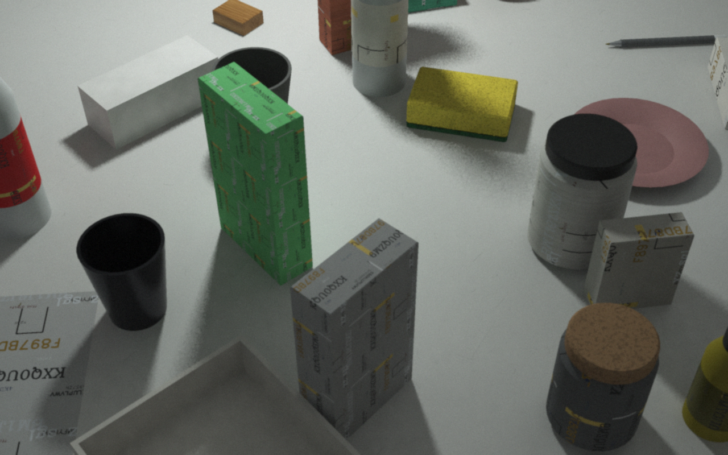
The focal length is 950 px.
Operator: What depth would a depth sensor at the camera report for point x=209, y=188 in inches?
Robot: 37.1 inches
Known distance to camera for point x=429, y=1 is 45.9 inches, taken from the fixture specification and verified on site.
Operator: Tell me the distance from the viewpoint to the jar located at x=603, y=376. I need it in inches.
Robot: 26.1 inches
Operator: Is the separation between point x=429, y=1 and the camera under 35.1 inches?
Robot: No
